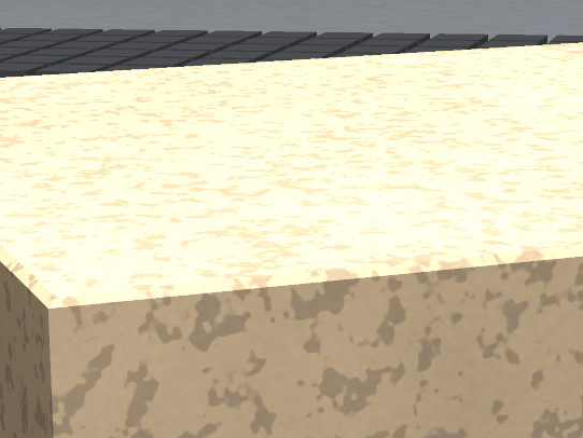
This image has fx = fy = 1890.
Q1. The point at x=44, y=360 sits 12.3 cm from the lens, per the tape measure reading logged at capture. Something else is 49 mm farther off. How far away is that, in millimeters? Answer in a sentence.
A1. Going by the figure you gave, it's 172 mm.

